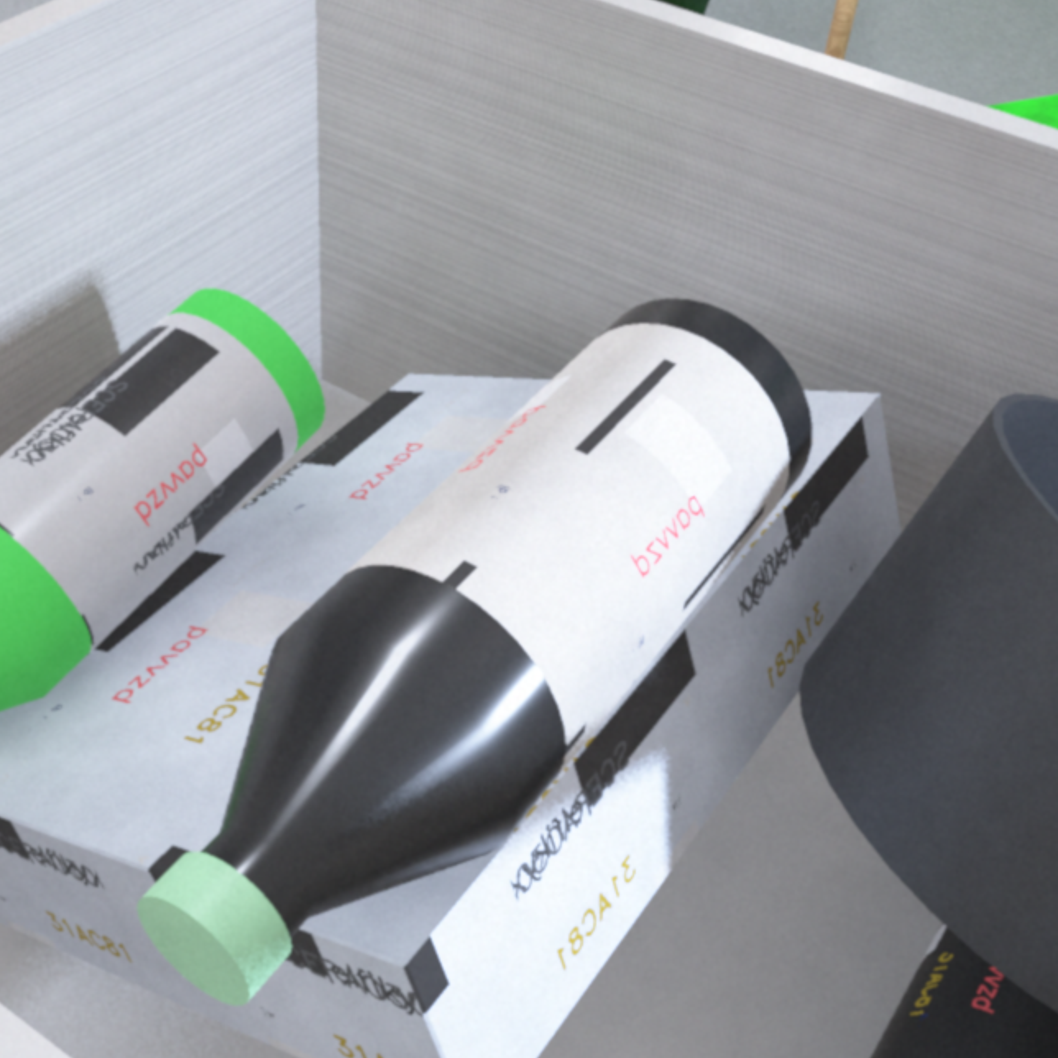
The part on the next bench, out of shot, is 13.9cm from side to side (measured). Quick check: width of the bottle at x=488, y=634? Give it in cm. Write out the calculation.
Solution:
Depth ≈ 34.0 cm
Edges: (370, 553), (572, 755)
Size in the image = √((572 - 370)² + (755 - 553)²) = 286 px
Focal length ≈ 1490 px
True size = depth × size in the image / focal length = 34.0 × 286 / 1490 = 6.5 cm
